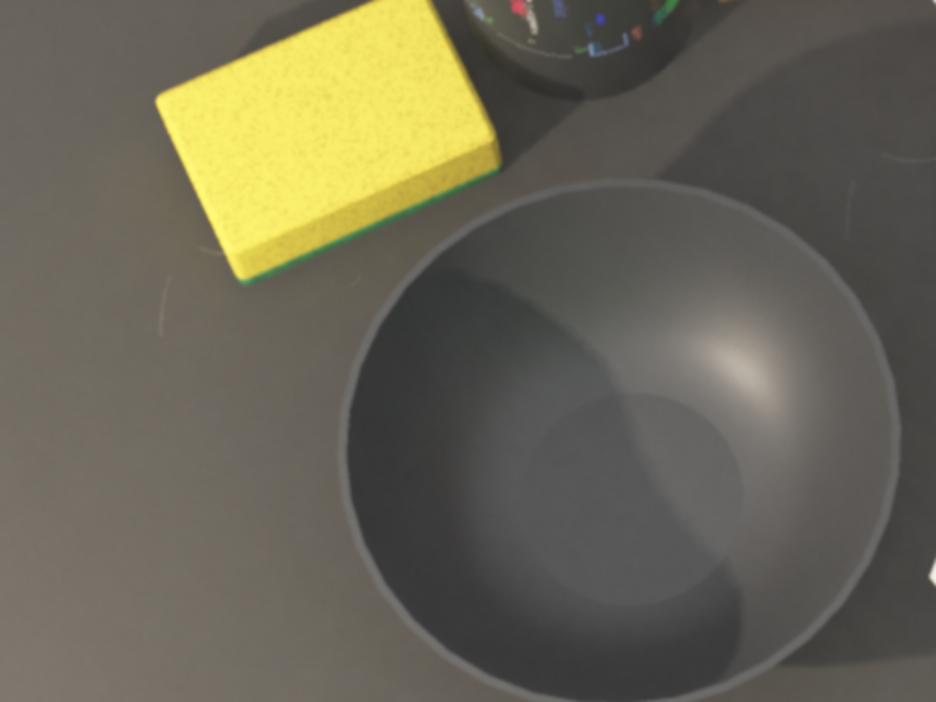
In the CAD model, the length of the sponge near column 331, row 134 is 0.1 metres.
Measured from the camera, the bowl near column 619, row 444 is 1.5 metres away.
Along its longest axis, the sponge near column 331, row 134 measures 0.1 metres.
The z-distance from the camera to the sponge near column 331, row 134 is 1.5 metres.
